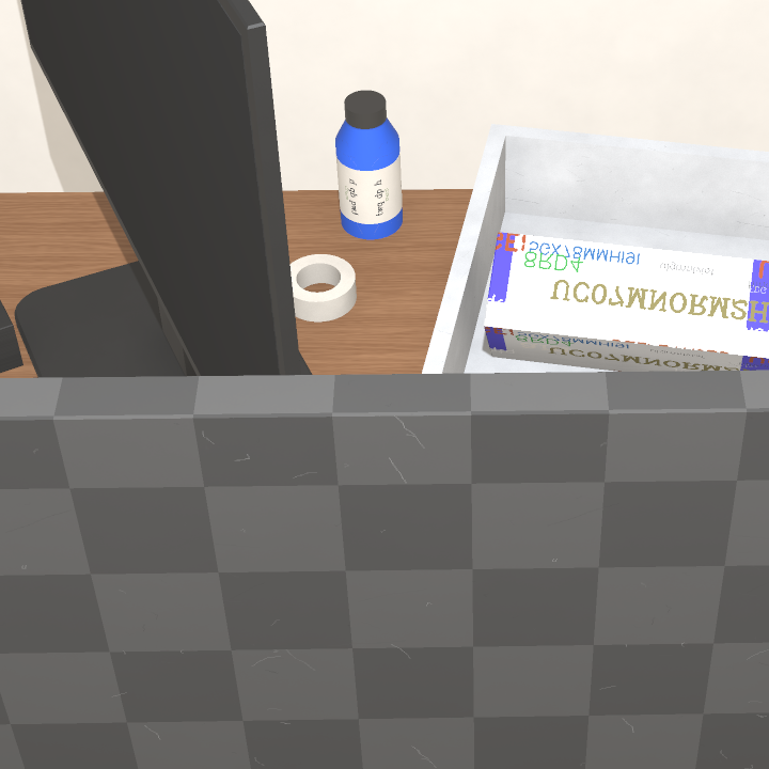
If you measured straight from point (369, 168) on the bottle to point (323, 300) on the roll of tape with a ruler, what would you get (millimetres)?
approximately 107 mm
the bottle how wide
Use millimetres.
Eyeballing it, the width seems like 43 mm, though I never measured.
approximately 46 mm
